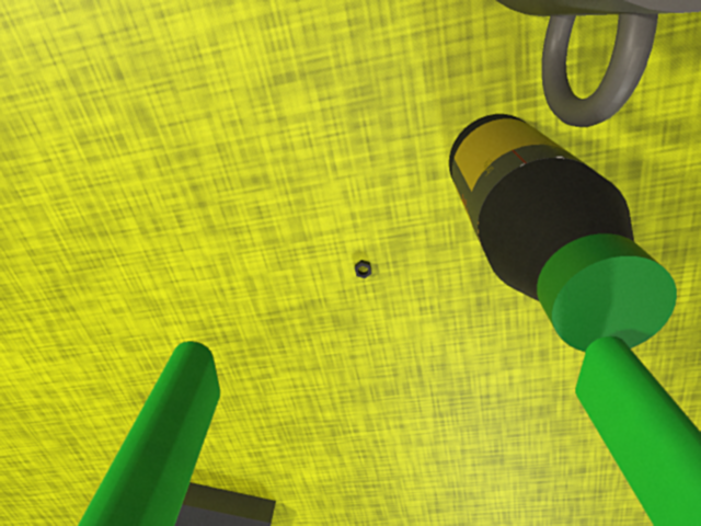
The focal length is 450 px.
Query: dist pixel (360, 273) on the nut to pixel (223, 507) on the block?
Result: 24.4 cm
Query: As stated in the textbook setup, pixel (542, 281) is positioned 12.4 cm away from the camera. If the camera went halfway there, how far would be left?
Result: 6.2 cm
